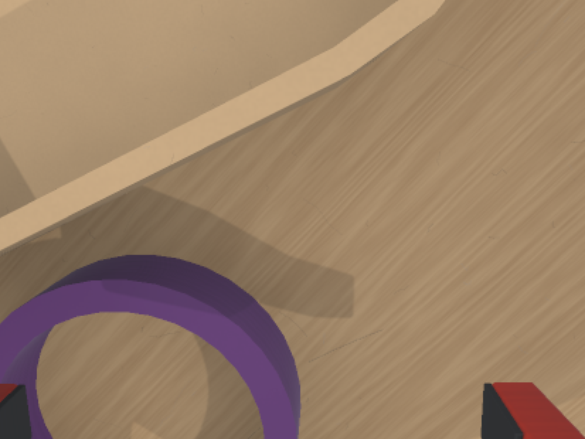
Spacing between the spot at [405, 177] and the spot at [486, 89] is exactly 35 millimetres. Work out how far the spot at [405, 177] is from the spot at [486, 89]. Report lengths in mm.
35
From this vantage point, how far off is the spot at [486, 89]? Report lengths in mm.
169
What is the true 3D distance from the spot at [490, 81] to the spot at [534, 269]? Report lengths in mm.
61
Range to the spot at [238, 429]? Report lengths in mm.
198
